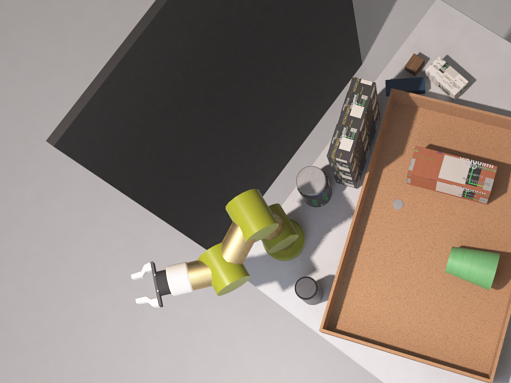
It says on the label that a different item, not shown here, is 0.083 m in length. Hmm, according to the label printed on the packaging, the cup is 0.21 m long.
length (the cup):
0.21 m
